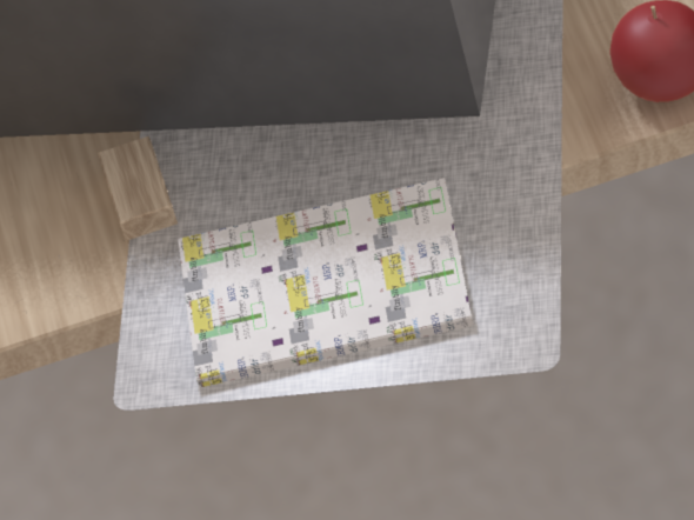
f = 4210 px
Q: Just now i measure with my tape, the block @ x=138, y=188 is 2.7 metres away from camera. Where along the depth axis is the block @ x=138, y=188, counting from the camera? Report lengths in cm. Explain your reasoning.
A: Depth: about 270.0 cm (given)
There's nothing to calculate: the depth is 270.0 cm.
